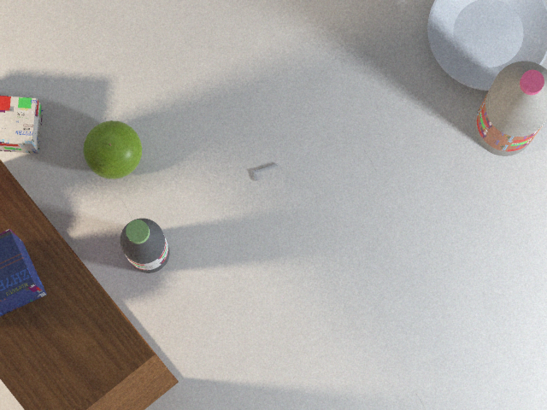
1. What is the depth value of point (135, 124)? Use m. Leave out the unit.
2.79
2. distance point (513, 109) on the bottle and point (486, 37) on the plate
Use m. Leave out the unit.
0.3
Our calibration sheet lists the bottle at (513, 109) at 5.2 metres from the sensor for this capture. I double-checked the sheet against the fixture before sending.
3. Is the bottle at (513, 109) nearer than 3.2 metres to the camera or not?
No
